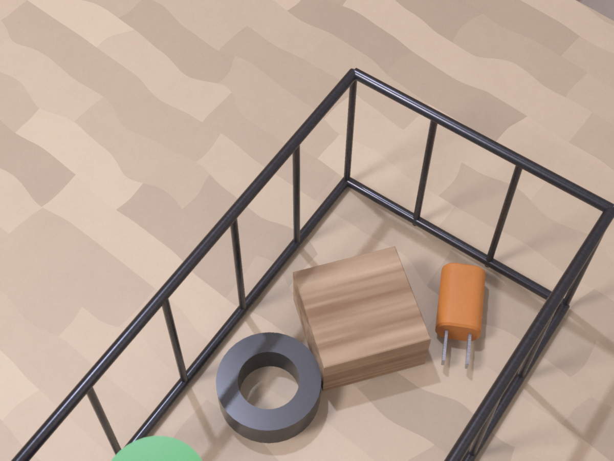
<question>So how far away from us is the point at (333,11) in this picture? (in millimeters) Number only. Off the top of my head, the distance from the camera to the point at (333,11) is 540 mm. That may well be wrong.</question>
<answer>686</answer>
